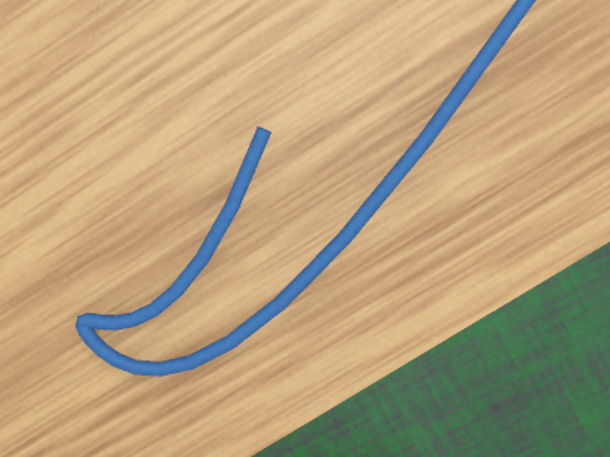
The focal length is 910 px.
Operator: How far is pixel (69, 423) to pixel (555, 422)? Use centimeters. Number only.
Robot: 22.6
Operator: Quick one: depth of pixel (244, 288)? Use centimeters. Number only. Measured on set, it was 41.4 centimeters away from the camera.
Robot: 41.4
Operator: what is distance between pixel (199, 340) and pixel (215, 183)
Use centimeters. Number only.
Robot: 7.4
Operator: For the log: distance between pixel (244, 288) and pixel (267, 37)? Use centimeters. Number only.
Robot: 11.2
